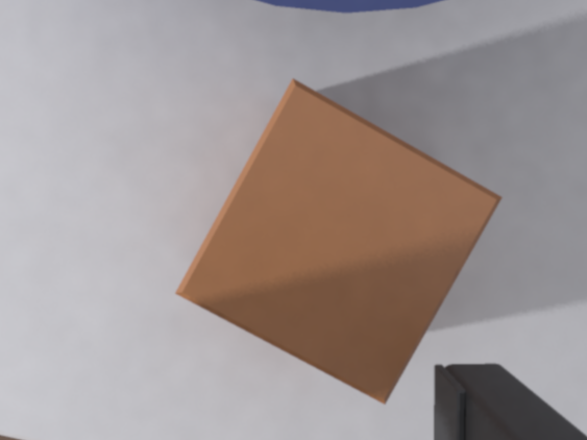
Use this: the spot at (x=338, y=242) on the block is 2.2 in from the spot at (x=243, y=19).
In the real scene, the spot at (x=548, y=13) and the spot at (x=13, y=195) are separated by 4.4 in, point to point.
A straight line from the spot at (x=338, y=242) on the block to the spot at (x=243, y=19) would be 2.2 in long.
